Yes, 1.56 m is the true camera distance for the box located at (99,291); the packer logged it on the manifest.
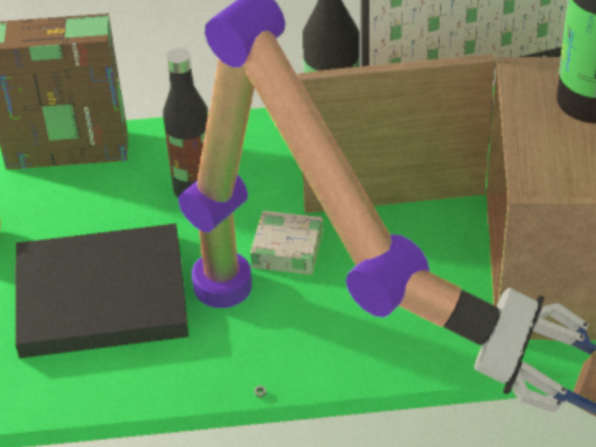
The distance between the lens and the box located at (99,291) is 1.56 m.
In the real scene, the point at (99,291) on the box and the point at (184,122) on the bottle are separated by 0.21 m, point to point.
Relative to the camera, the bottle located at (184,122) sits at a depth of 1.6 m.
